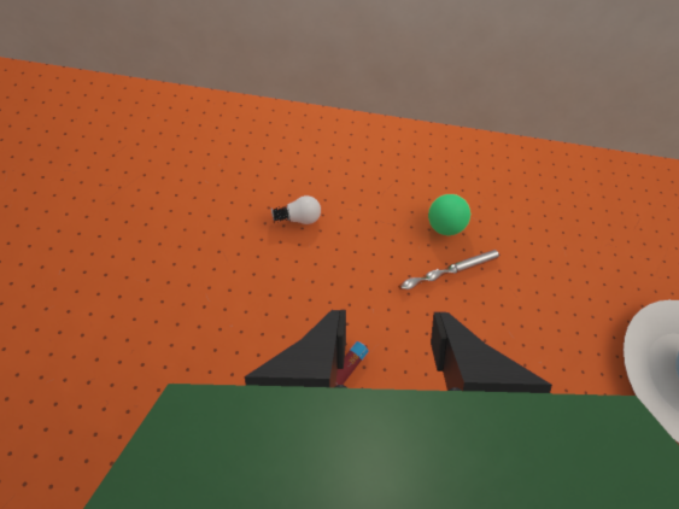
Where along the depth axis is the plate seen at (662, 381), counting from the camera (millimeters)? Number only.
361
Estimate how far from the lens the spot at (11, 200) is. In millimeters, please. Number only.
403
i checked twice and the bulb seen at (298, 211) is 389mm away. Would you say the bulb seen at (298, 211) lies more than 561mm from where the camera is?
No
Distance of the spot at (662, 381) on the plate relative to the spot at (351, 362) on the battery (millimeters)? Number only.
299
